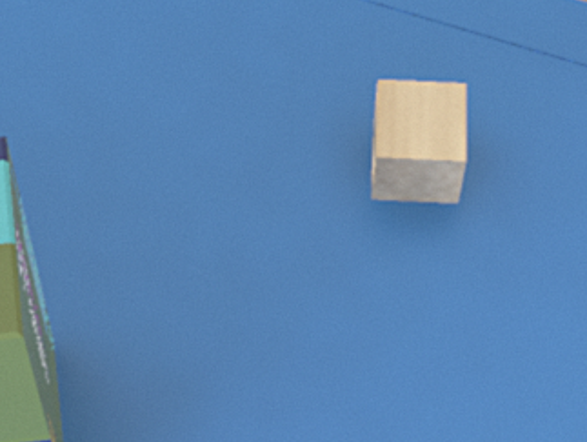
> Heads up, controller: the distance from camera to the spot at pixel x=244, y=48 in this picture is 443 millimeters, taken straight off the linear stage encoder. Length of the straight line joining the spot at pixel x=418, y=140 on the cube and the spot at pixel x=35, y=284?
92 millimeters
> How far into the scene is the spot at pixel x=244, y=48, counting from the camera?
443 millimeters
